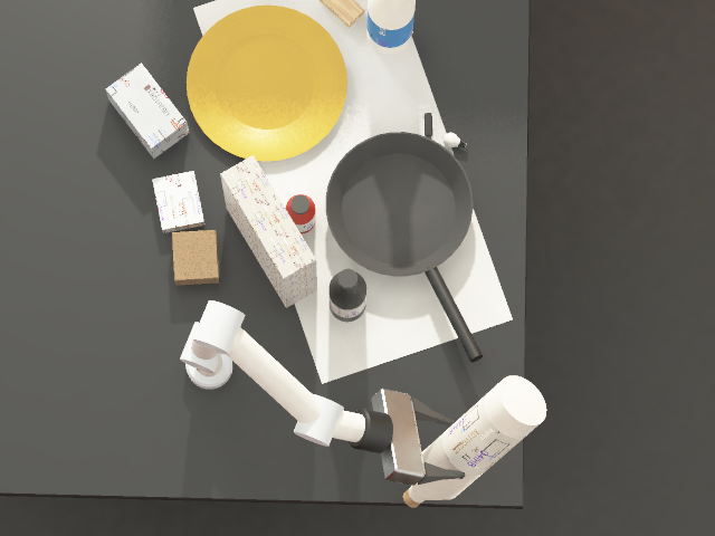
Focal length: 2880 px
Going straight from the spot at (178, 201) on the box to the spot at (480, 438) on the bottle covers 2.2 ft.
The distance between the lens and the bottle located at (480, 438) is 14.4 ft.
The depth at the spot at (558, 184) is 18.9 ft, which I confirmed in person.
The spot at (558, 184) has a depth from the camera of 18.9 ft.
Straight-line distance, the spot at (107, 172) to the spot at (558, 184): 3.8 ft.
